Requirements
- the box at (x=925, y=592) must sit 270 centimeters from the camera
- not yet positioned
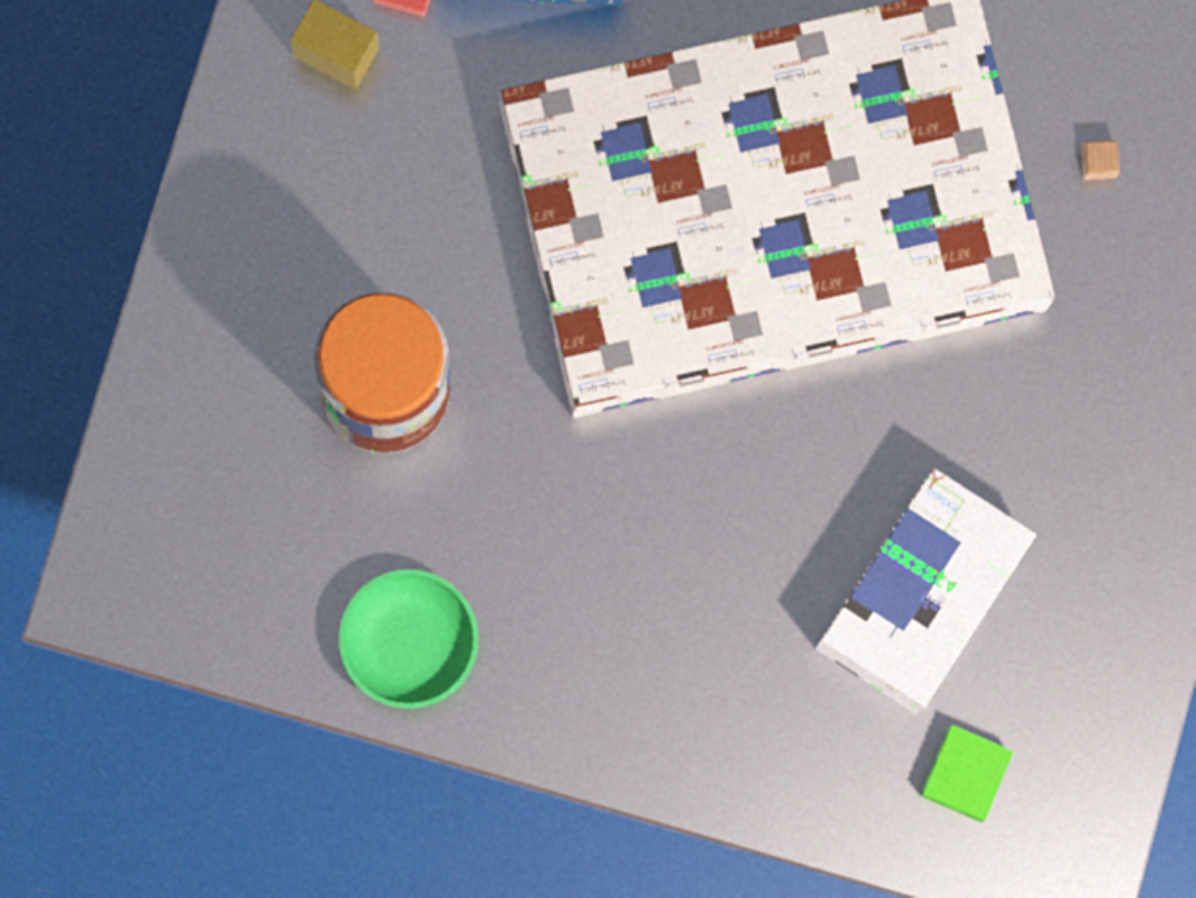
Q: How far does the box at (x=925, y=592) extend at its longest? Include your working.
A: Distance from the camera: about 290.5 cm
Endpoints: (866, 682), (984, 502)
Span in the image = sqrt((984 - 866)^2 + (682 - 502)^2) = 215 px
Focal length: about 4610 px
Physical span = distance from the camera * span in the image / focal length = 290.5 * 215 / 4610 = 13.5 cm
